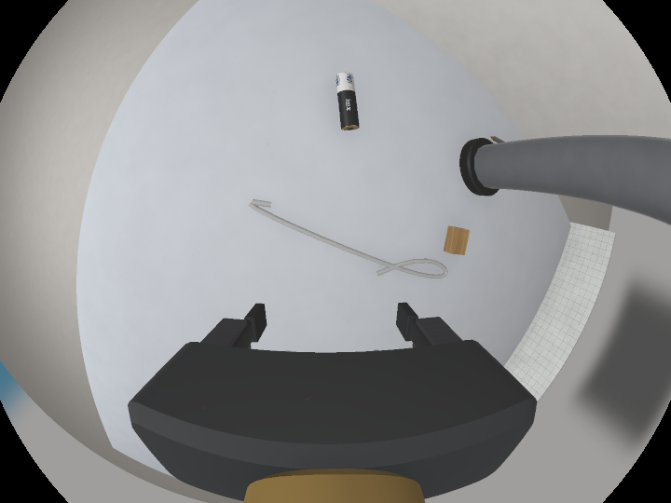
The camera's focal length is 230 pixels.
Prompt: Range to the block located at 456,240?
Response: About 288 mm.

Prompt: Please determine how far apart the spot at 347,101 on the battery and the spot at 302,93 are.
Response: About 55 mm.

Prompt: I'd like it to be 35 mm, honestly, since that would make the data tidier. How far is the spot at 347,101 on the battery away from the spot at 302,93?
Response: About 55 mm.

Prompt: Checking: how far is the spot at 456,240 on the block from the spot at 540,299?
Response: About 420 mm.

